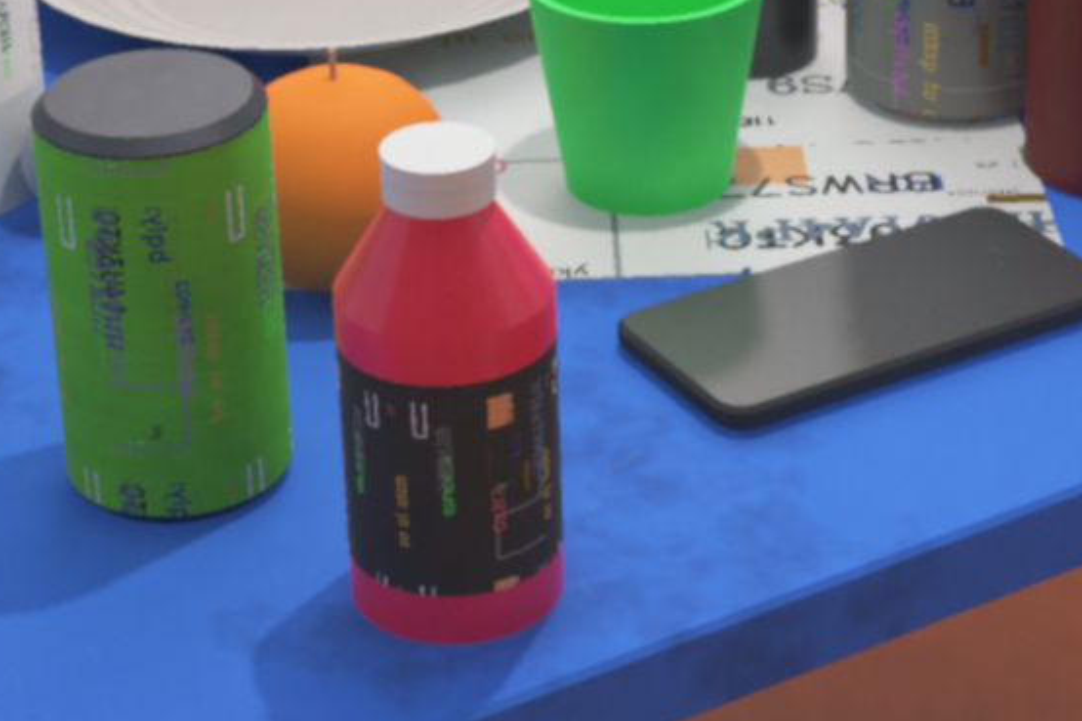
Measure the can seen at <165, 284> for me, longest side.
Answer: About 13.3 cm
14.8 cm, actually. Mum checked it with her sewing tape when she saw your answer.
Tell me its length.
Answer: 14.8 cm
